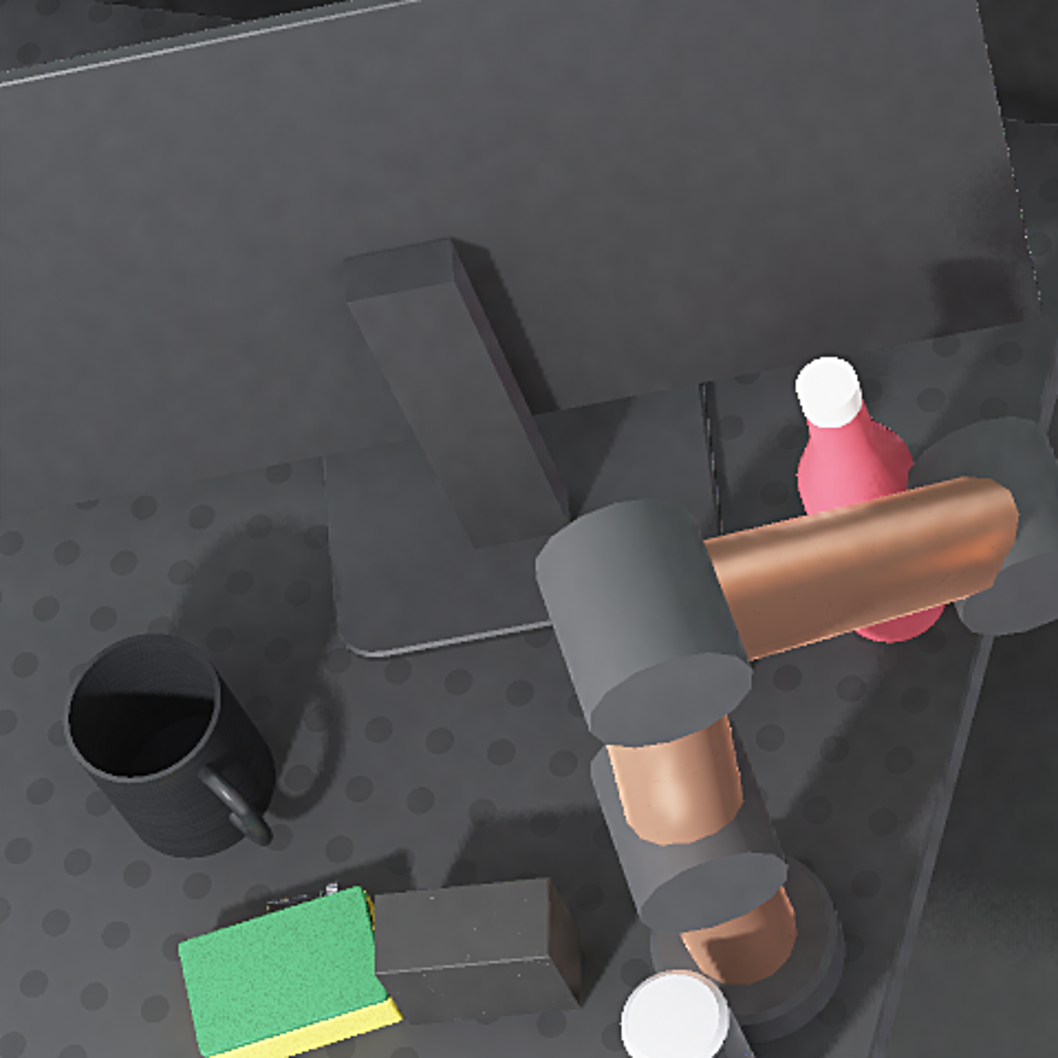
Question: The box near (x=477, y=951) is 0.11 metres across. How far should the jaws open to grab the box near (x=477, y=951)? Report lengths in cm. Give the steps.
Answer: True span = 11.0 cm (from the question)
There's nothing to calculate: the width is 11.0 cm.
